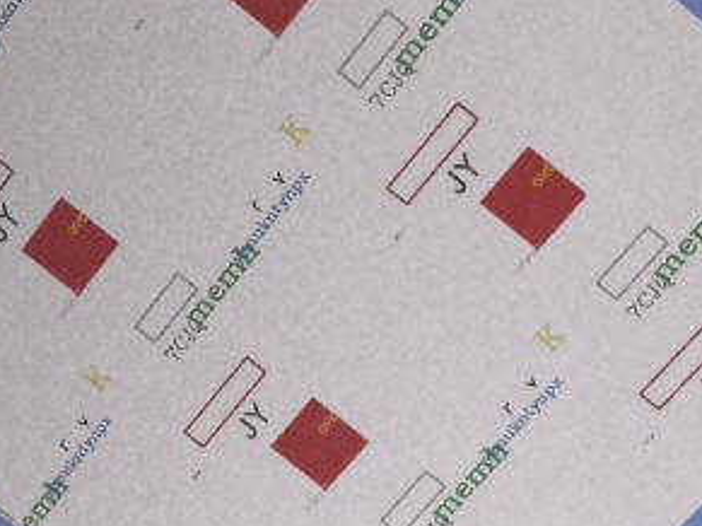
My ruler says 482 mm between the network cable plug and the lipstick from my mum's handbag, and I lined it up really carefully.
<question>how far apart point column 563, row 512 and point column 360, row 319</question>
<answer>Straight-line distance, point column 563, row 512 to point column 360, row 319: 74 mm.</answer>
